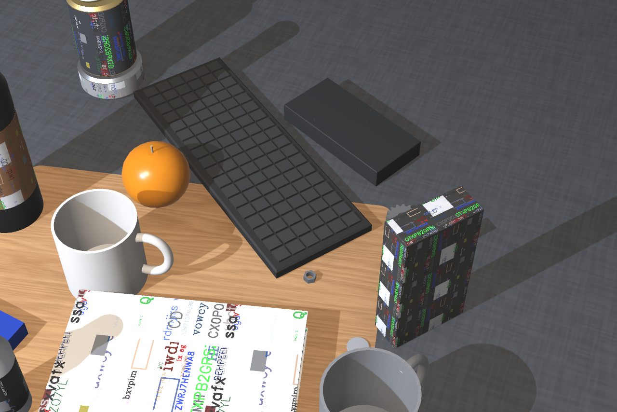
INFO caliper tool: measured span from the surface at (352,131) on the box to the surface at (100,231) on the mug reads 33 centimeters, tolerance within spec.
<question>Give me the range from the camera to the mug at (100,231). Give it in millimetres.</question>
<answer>Roughly 1066 mm.</answer>
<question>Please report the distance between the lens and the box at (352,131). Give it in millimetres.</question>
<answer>Roughly 1178 mm.</answer>
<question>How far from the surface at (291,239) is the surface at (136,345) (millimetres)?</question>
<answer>Roughly 217 mm.</answer>
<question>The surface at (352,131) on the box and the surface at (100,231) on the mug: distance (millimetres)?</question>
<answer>330 mm.</answer>
